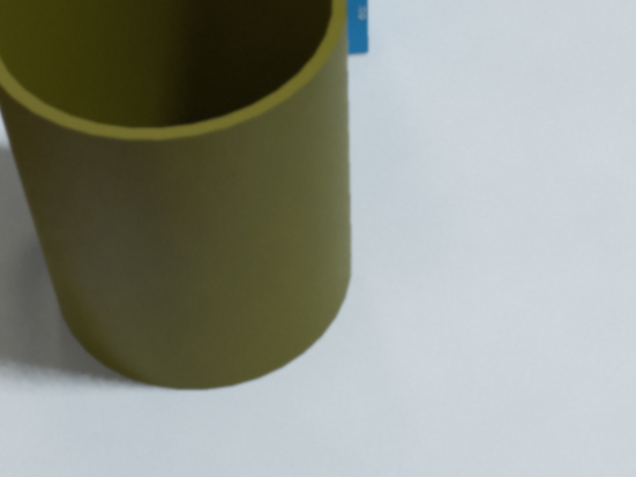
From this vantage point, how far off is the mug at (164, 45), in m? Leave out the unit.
0.362
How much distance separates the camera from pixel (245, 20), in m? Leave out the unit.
0.352
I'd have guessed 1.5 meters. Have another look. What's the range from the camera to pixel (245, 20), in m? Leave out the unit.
0.352
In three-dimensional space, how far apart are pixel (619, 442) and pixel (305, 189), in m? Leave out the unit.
0.101
